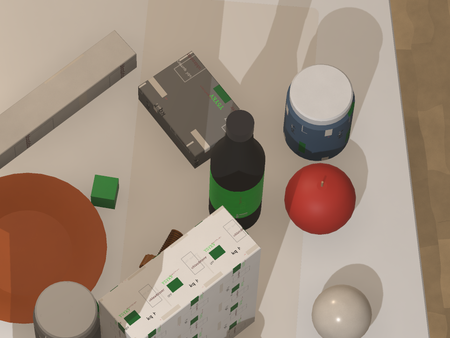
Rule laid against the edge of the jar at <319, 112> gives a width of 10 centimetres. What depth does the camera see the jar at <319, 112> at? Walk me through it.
Physical size ≈ 10.0 cm (given)
Endpoints: (285, 107), (352, 117)
Size in pixels = √((352 - 285)² + (117 - 107)²) = 68 px
Focal length ≈ 2500 px
Distance = focal length · physical size / size in pixels = 2500 · 10.0 / 68 = 367.6 cm
